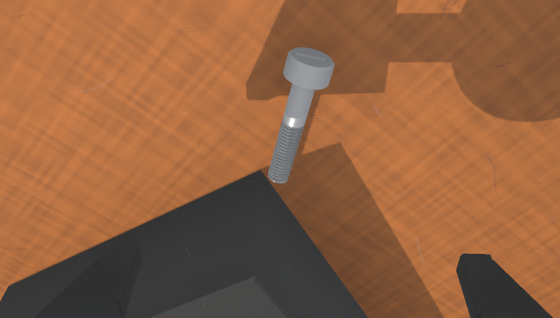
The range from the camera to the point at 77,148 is 0.19 meters.
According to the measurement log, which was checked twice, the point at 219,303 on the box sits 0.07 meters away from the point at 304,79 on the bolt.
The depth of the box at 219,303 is 0.15 meters.
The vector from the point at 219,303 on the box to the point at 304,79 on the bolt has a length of 0.07 meters.
